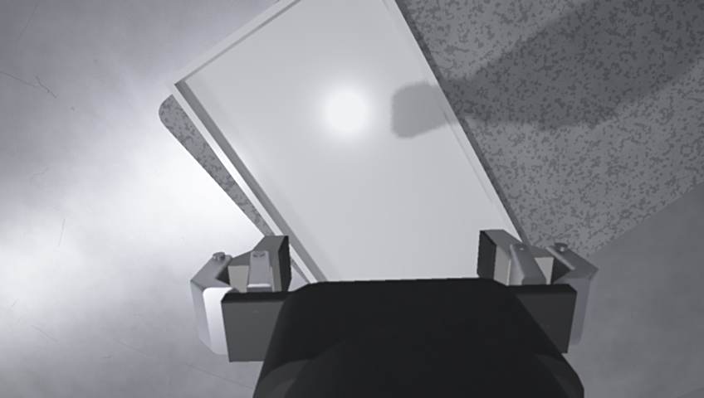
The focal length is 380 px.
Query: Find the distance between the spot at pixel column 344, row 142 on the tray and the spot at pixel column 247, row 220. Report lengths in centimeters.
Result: 11.1 centimeters
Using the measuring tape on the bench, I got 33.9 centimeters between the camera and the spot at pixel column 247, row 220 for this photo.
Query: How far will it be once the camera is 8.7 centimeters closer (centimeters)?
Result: 25.2 centimeters
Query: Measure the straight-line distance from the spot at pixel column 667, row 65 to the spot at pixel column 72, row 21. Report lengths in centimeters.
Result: 47.1 centimeters
